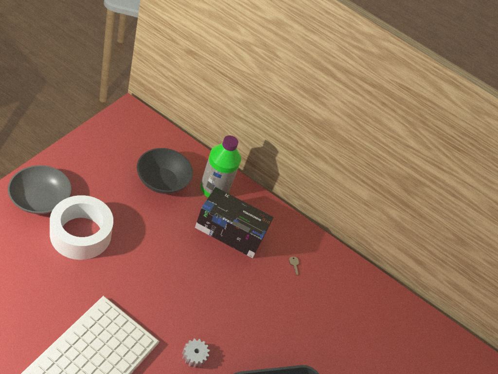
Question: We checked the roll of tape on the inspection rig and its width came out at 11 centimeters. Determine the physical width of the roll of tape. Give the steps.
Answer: True span ≈ 11.0 cm (given)
So the width is 11.0 cm.
